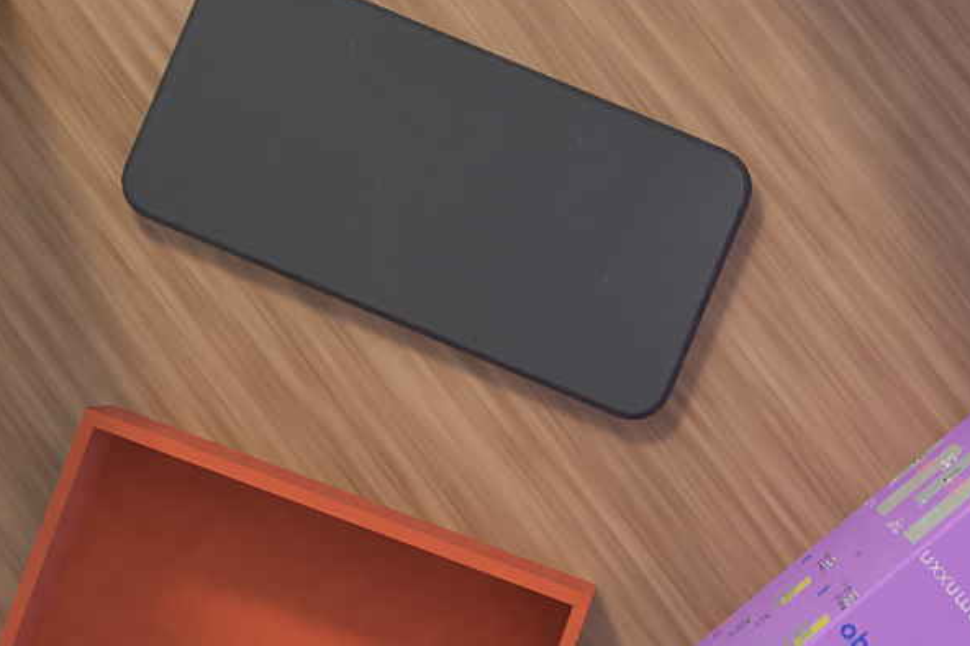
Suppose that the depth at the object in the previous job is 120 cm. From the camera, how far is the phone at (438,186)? ~86.9 cm.
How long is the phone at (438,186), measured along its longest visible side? ~14.8 cm.
